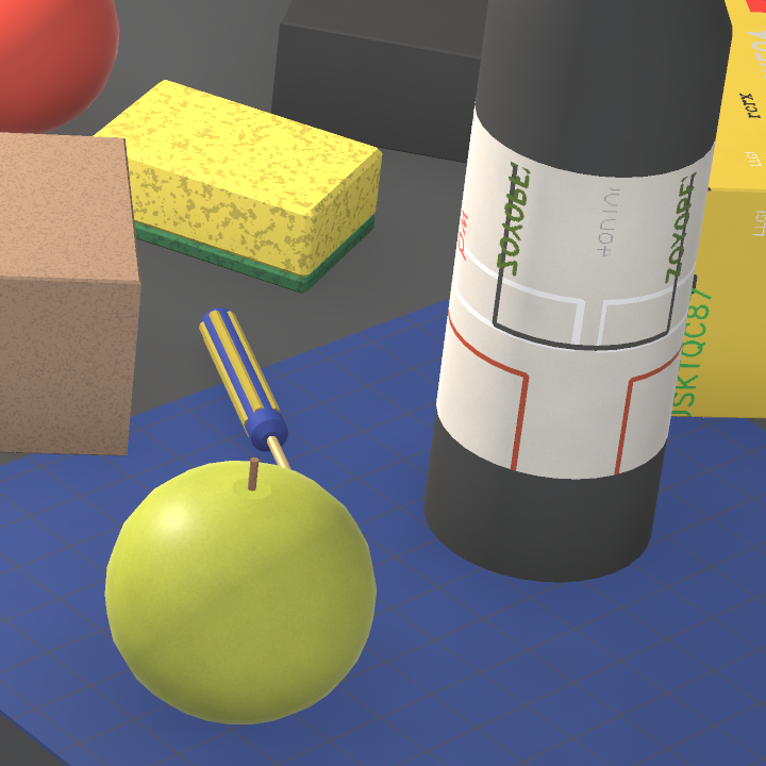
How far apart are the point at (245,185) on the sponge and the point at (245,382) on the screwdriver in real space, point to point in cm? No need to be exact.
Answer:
10 cm
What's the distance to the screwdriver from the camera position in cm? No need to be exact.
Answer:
143 cm
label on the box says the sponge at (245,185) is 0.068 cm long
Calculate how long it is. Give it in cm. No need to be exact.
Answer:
0.068 cm can't be right. It looks like about 9 cm.
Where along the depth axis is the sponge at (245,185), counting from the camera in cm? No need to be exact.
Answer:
150 cm
